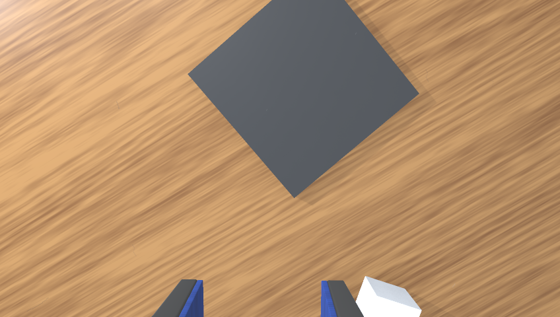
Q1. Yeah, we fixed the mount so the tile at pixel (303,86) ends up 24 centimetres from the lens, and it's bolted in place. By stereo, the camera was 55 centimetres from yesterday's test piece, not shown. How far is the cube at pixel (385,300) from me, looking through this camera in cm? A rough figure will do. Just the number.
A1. 23

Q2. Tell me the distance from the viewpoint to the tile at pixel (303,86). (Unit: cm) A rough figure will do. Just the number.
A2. 24

